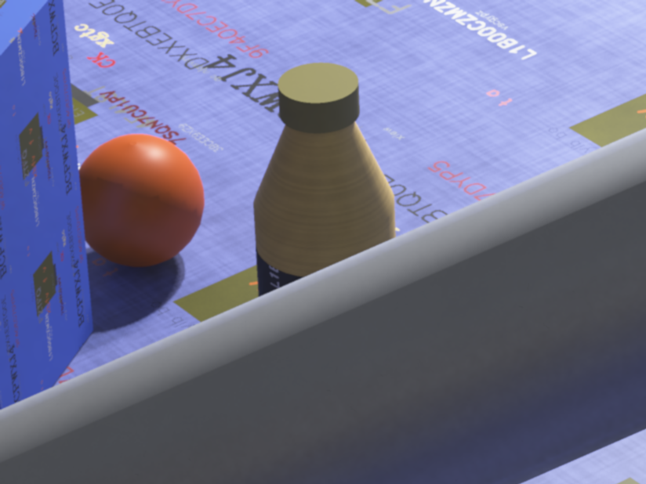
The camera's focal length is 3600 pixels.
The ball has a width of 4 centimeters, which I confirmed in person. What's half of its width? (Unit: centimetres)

2

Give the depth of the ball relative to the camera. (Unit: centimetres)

116

